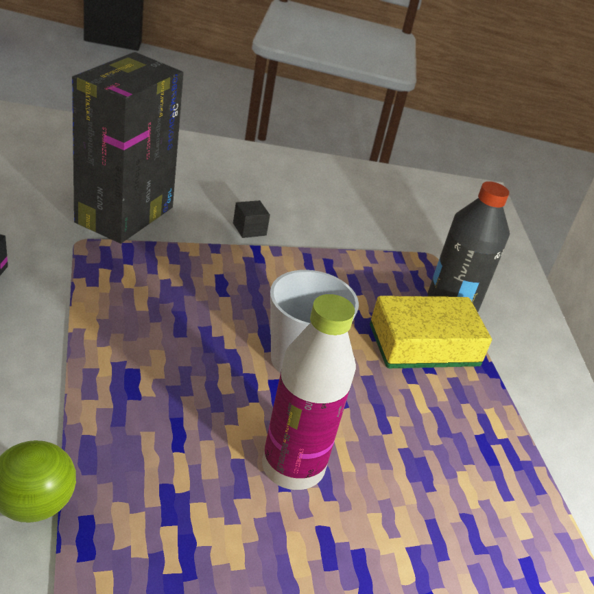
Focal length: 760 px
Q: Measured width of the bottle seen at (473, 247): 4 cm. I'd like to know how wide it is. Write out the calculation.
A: True span ≈ 4.0 cm, as given
There's nothing to calculate: the width is 4.0 cm.
